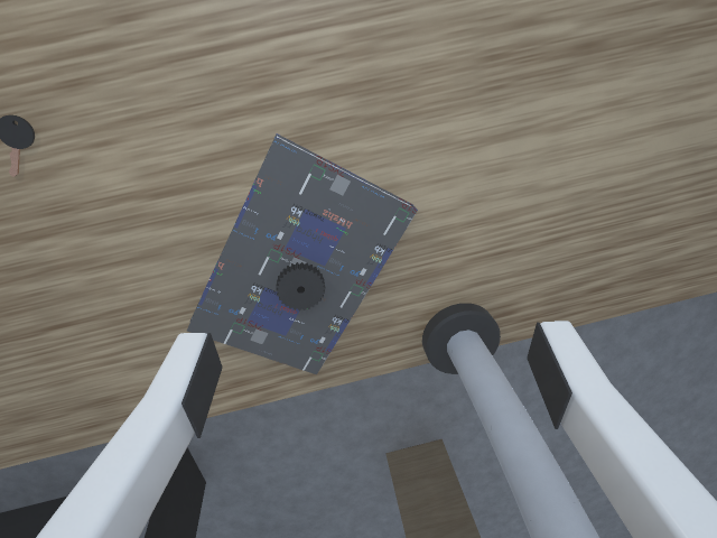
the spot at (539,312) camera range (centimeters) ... 53
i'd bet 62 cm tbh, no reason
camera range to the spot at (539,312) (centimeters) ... 53
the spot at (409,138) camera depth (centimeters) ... 41.5
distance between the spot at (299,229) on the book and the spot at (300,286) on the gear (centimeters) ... 5.6
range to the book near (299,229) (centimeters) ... 42
